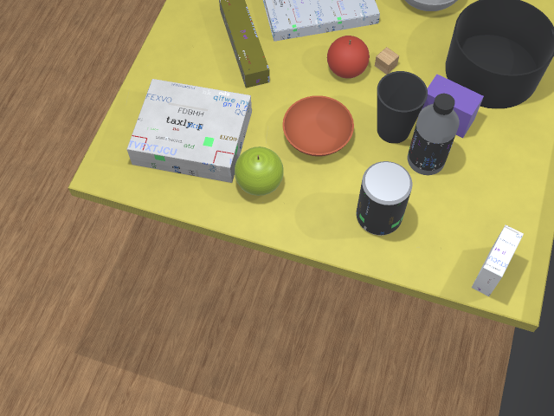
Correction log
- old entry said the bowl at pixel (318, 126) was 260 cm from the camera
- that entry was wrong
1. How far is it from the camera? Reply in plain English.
Somewhere near 126.3 cm.
